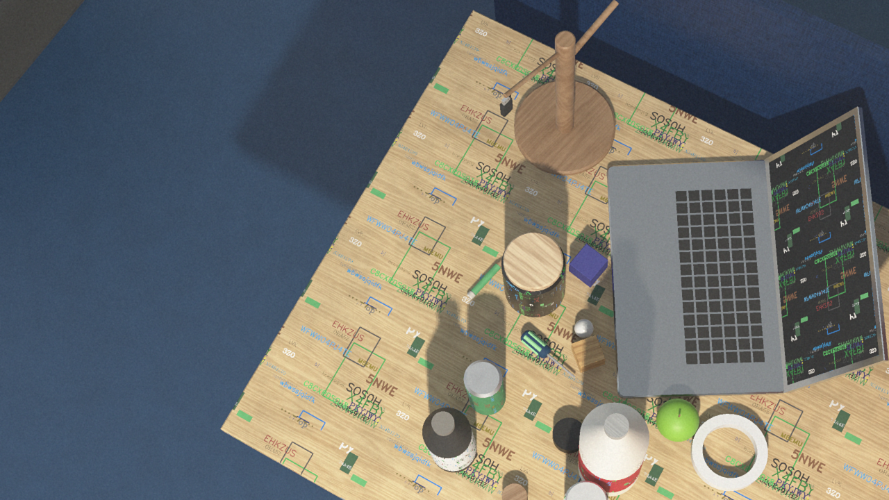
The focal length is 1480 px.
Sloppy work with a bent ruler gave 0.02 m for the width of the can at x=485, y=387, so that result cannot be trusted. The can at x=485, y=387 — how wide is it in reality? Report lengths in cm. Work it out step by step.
Distance: about 201.1 cm
Endpoints: (467, 392), (502, 382)
Apparent size = sqrt((502 - 467)^2 + (392 - 382)^2) = 36 px
Actual size = distance * apparent size / focal length = 201.1 * 36 / 1480 = 4.9 cm
